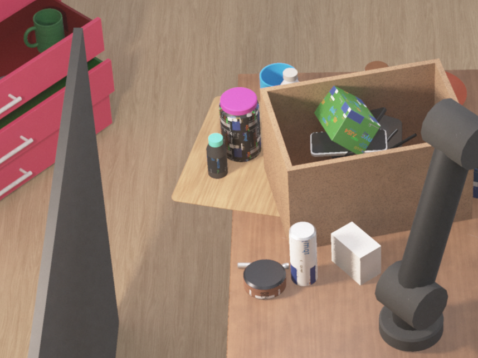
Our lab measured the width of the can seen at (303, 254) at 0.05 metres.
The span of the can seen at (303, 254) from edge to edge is 0.05 metres.
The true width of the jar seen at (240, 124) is 0.08 metres.
